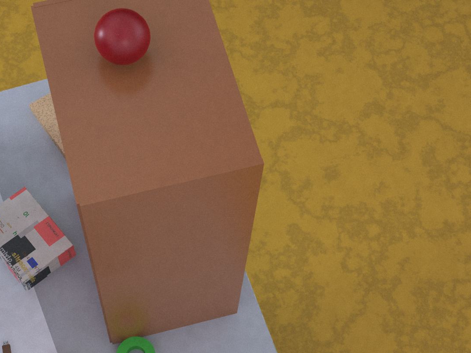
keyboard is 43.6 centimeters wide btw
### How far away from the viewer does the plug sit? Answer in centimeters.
149.9 centimeters.

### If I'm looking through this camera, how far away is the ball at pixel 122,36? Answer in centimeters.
104.8 centimeters.

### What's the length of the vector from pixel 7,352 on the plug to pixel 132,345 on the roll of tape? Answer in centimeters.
20.7 centimeters.

